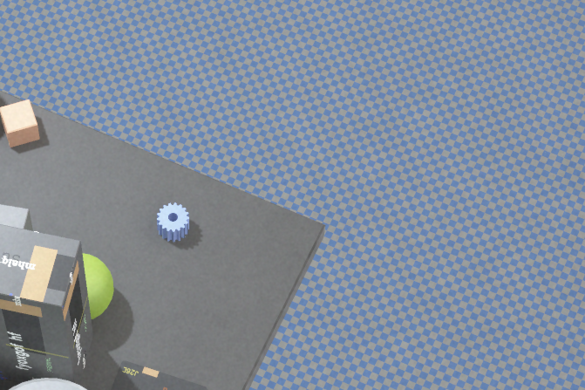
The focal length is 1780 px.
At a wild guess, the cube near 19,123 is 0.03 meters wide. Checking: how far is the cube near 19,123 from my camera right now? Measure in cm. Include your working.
Real size ≈ 3.3 cm
Opposite edges: (3, 127), (35, 118)
Apparent size = √((35 - 3)² + (127 - 118)²) = 33 px
Depth = focal length · real size / apparent size = 1780 · 3.3 / 33 = 178.0 cm
